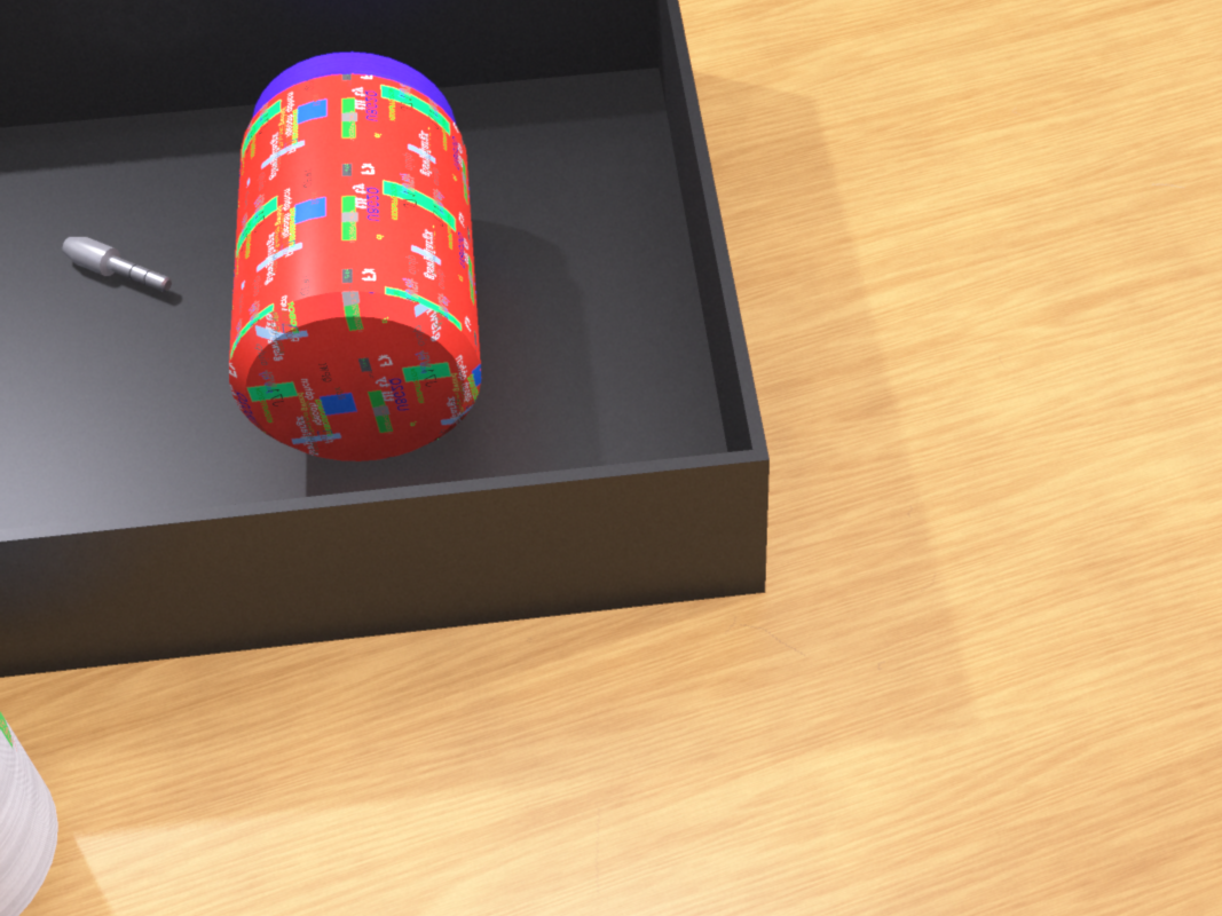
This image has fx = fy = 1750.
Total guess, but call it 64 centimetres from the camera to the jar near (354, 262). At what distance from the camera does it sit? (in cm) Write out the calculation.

Actual size ≈ 8.5 cm
Edge pixels: (235, 257), (472, 257)
Apparent size = 472 - 235 = 237 px
Depth = focal length · actual size / apparent size = 1750 · 8.5 / 237 = 62.8 cm
